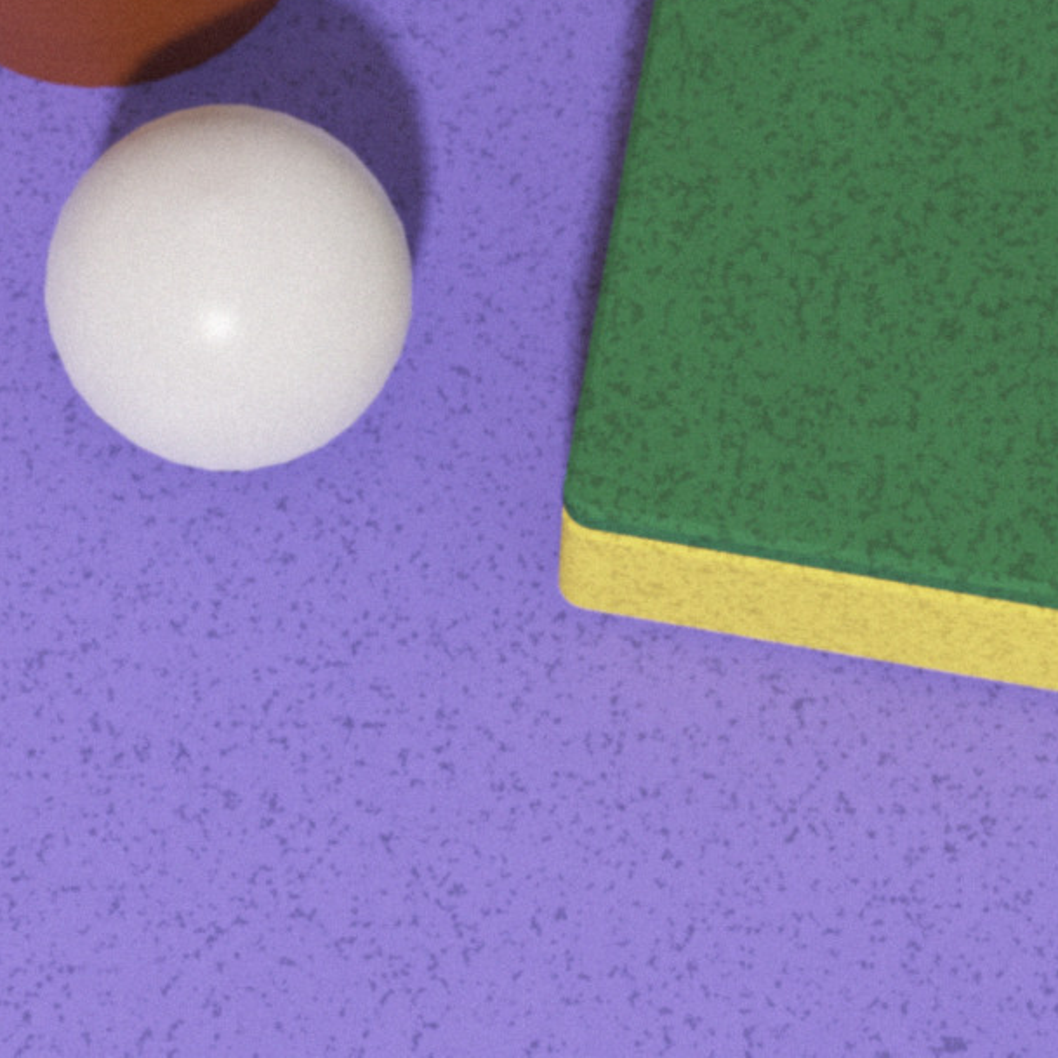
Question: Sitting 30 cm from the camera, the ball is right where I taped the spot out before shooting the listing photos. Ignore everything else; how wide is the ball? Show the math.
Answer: Distance ≈ 30.0 cm (as stated)
Edge pixels: (46, 287), (410, 287)
Size in the image = 410 − 46 = 364 px
Focal length ≈ 2660 px
Physical size = distance × size in the image ÷ focal length = 30.0 × 364 ÷ 2660 = 4.1 cm
